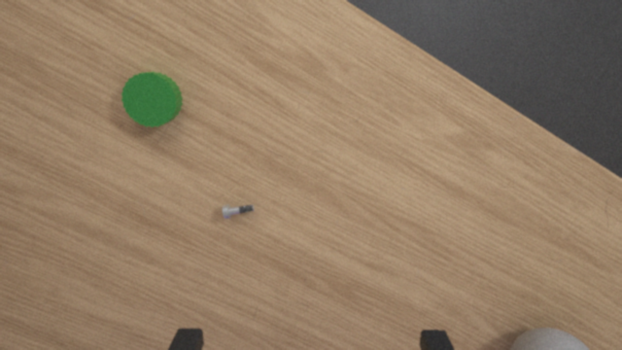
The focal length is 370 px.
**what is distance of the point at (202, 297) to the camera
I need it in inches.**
12.6

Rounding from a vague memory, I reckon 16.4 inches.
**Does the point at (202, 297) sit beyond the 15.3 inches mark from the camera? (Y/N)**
N

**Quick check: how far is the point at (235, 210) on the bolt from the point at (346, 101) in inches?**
4.6

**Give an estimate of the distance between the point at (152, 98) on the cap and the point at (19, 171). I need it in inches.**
4.9

